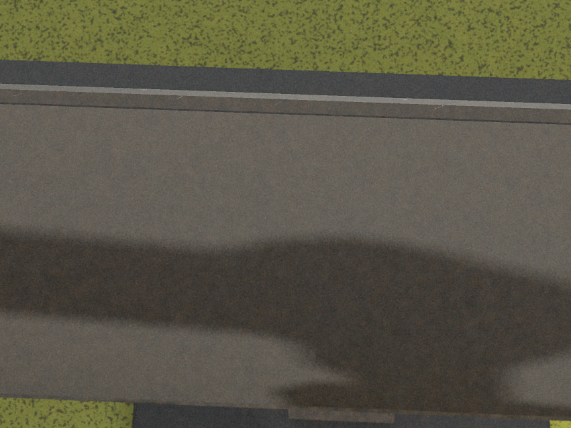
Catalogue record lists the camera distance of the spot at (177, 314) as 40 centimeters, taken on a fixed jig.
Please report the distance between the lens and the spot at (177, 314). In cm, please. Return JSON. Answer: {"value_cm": 40}
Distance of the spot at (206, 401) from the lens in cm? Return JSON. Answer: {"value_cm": 50}
